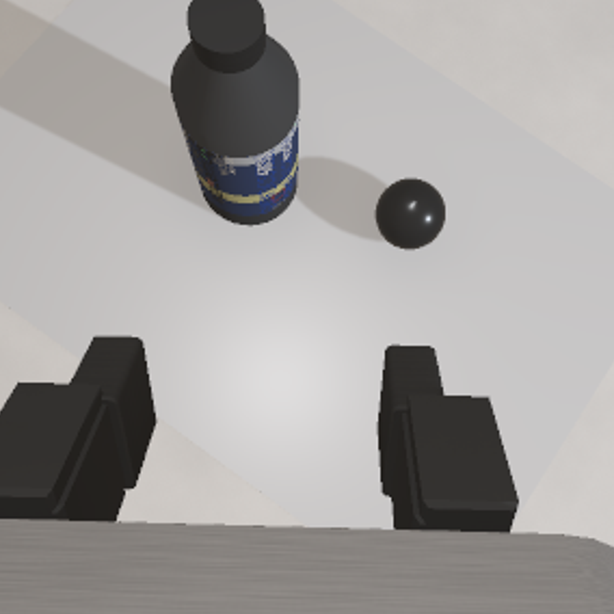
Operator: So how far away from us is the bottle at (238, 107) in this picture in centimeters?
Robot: Its depth is about 28 centimeters.
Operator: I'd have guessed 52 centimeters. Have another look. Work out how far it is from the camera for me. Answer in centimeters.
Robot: I'd say 28 centimeters.
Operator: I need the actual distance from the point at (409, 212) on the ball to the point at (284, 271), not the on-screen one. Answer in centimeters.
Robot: They're about 8 centimeters apart.
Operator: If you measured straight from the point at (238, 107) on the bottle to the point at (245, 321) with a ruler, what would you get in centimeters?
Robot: Around 13 centimeters.
